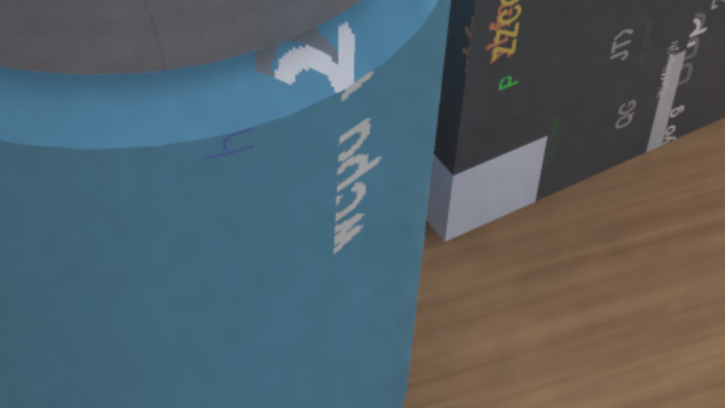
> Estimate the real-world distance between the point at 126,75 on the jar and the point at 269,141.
1.6 centimeters
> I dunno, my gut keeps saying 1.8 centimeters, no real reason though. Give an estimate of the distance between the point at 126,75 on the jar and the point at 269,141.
1.6 centimeters
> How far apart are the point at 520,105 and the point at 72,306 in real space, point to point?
10.2 centimeters
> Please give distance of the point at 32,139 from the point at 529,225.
13.2 centimeters
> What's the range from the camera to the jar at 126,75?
14.5 centimeters
